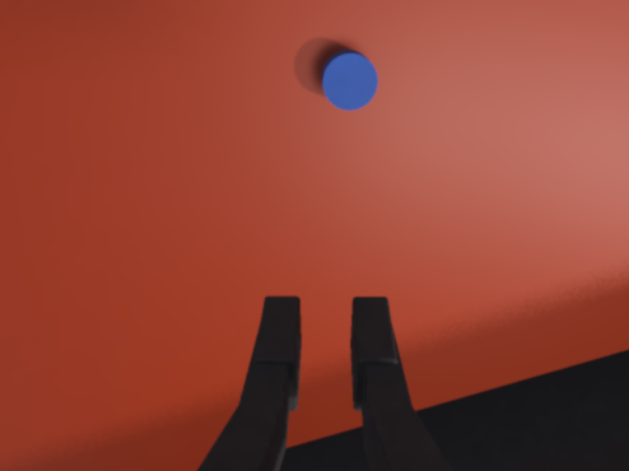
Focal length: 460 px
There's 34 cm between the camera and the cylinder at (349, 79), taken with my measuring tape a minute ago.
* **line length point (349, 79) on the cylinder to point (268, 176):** 11 cm
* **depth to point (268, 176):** 40 cm
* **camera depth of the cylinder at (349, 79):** 34 cm
